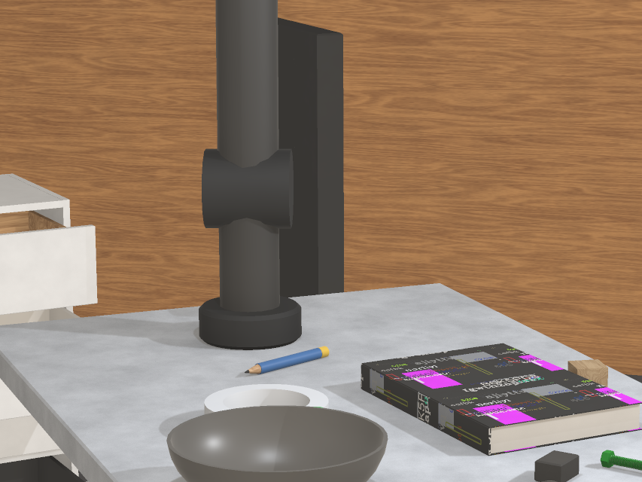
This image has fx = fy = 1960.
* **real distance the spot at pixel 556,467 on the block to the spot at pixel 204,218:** 0.55 m
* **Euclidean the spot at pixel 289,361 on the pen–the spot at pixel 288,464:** 0.33 m
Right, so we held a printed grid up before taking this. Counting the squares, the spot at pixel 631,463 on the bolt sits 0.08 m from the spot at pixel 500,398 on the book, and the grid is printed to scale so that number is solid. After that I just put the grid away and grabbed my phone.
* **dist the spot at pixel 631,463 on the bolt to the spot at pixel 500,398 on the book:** 0.08 m
